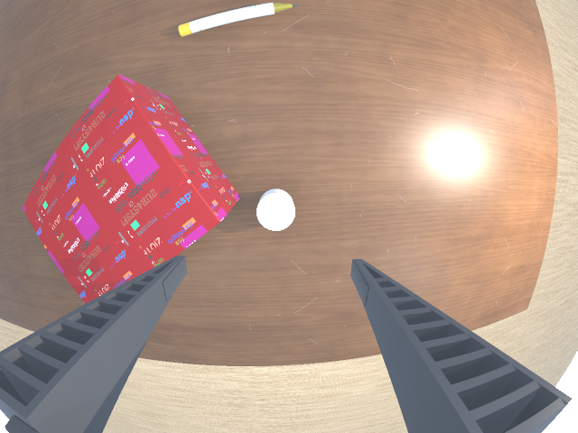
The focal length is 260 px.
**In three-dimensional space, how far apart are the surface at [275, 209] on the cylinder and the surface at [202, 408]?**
1.78m.

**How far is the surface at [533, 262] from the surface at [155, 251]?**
0.549m.

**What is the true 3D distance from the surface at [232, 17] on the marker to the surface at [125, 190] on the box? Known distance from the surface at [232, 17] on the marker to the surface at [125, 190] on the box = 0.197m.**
0.197m.

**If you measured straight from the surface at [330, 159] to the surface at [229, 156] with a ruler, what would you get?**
0.102m.

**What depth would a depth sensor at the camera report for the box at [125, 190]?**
0.158m.

